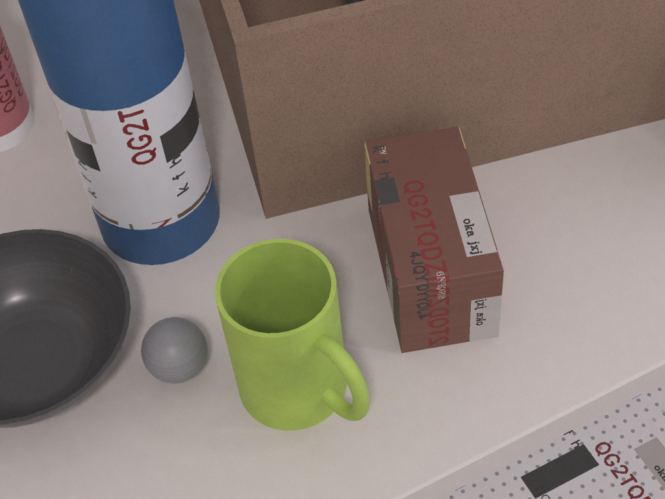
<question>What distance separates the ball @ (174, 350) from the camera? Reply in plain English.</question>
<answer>The depth of the ball @ (174, 350) is 0.75 metres.</answer>
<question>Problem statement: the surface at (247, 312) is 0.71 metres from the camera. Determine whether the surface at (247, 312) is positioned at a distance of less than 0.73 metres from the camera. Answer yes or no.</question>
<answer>yes</answer>
